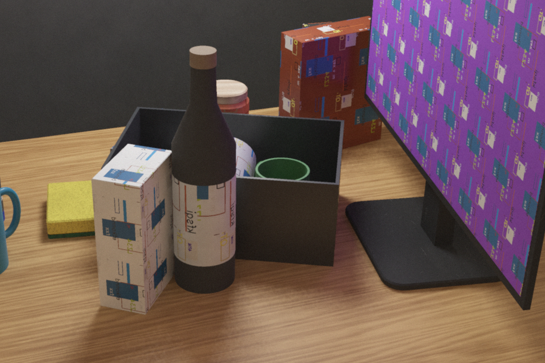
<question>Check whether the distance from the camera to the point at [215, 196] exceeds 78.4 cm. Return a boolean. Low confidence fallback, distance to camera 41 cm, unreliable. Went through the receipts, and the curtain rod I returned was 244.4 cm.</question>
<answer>True</answer>
